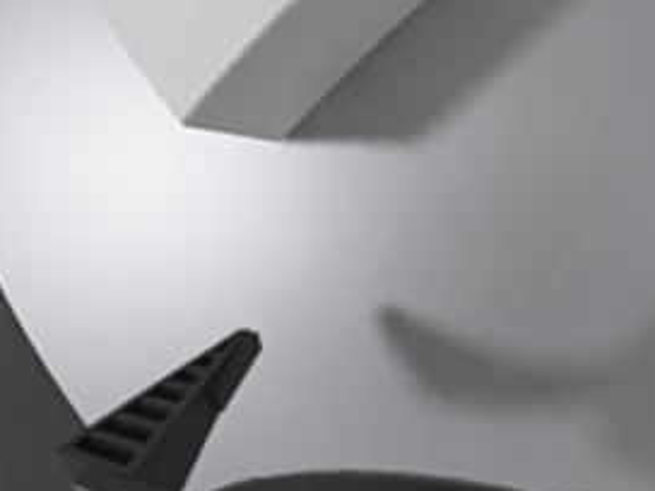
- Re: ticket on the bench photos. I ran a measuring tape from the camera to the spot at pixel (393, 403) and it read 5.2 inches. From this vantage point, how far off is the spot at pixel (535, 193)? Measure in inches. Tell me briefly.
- Depth: 4.5 inches.
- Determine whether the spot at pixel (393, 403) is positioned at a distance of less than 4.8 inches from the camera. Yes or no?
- No.
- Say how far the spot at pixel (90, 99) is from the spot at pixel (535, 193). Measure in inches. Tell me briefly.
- 5.3 inches
